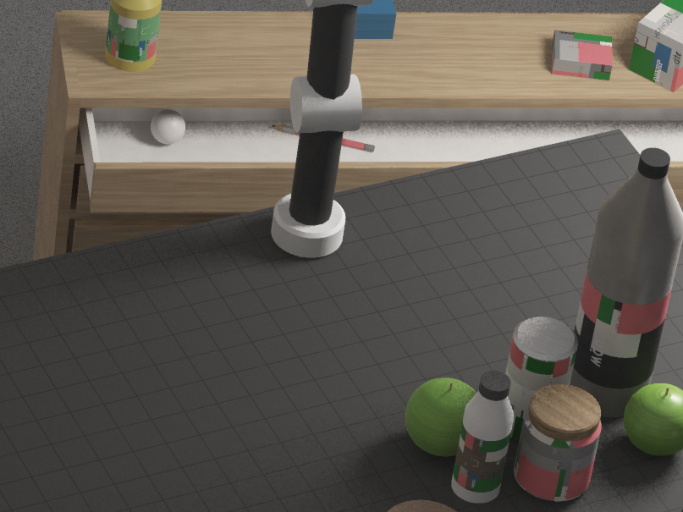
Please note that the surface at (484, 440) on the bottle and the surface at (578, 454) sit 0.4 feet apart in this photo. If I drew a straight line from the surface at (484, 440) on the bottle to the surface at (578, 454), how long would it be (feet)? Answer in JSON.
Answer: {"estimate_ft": 0.4}
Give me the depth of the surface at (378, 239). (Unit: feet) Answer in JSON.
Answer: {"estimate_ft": 17.9}
